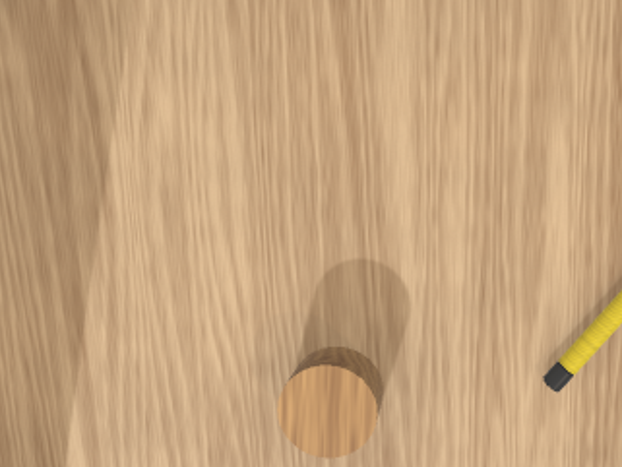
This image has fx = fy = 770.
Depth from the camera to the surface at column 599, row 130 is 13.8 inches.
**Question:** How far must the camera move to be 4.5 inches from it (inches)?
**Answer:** Going by the figure you gave, it's 9.3 inches.

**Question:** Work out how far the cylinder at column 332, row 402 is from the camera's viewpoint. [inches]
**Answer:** The camera is 14.3 inches from the cylinder at column 332, row 402.

